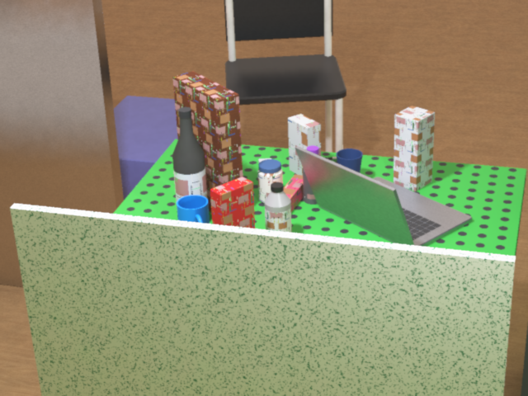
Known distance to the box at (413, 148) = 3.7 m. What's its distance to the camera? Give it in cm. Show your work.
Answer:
Distance from the camera: about 370.0 cm (from the question)
So the depth is 370.0 cm.
